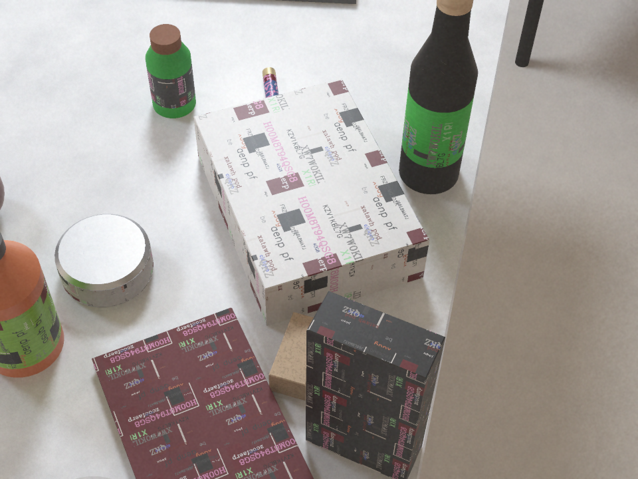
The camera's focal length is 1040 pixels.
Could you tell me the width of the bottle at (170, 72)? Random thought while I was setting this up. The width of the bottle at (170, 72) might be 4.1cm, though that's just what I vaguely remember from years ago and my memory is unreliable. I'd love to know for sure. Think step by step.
Depth: about 103.1 cm
Opposite edges: (148, 74), (192, 67)
Apparent size = sqrt((192 - 148)^2 + (74 - 67)^2) = 45 px
Real size = depth * apparent size / focal length = 103.1 * 45 / 1040 = 4.5 cm
